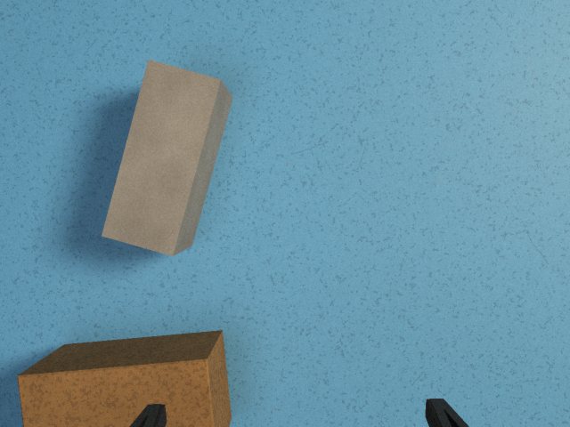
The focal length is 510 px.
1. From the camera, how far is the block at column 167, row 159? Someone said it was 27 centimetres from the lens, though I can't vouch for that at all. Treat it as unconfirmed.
approx. 24.3 centimetres
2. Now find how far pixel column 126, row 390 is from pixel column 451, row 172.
approx. 20.4 centimetres
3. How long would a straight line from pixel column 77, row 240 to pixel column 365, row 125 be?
approx. 17.5 centimetres
